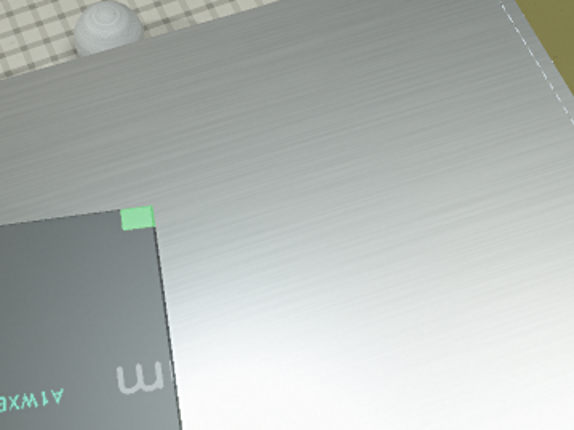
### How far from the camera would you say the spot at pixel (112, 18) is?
The spot at pixel (112, 18) sits about 107.9 cm away.

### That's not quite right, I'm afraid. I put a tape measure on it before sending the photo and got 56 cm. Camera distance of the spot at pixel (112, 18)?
56 cm, as you mentioned.

